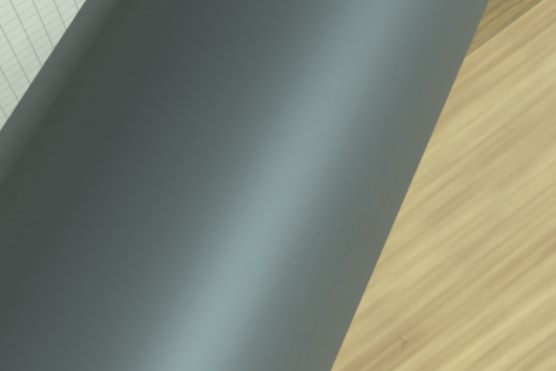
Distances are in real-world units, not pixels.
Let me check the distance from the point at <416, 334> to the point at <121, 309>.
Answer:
About 467 millimetres apart.
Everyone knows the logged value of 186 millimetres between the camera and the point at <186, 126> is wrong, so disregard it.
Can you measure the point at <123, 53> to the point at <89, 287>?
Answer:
Somewhere around 37 millimetres.
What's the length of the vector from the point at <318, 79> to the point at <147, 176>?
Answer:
approx 29 millimetres
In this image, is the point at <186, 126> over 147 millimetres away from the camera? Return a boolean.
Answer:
true
